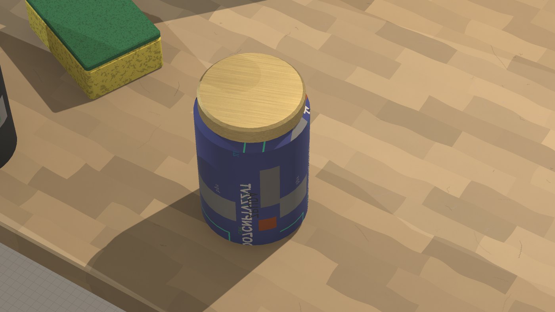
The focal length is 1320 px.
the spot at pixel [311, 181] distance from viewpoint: 103 centimeters
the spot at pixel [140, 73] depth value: 110 centimeters
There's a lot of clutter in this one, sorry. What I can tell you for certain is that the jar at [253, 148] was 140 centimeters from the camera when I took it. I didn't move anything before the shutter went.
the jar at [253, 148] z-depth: 140 centimeters
